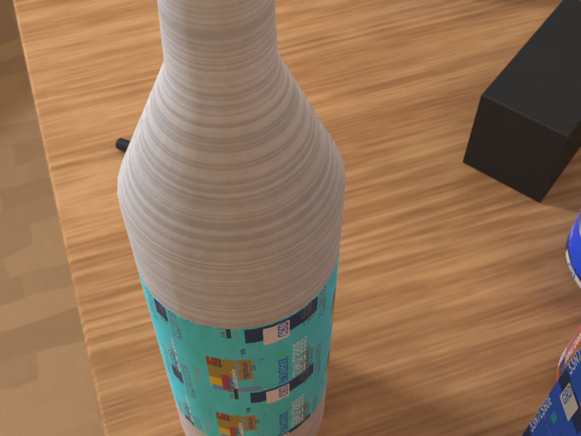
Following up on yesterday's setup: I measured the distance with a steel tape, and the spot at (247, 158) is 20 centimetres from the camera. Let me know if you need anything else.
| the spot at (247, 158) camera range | 20 centimetres |
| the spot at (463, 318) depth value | 40 centimetres |
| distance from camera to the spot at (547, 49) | 44 centimetres |
